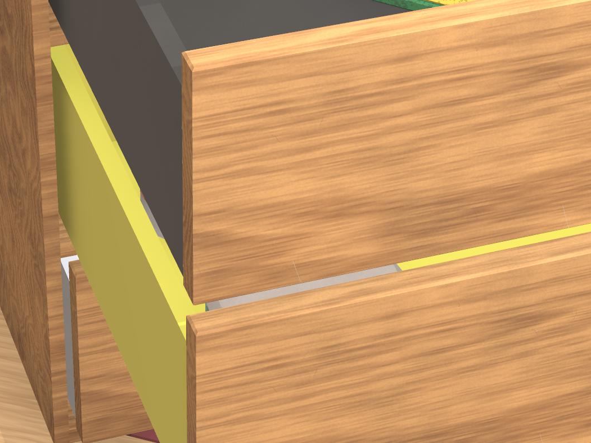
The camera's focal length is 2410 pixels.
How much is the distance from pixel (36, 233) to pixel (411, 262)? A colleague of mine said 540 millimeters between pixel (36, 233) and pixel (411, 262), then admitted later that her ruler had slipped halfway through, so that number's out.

169 millimeters

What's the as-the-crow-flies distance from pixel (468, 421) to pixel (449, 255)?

139 millimeters

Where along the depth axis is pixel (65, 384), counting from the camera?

1122 millimeters

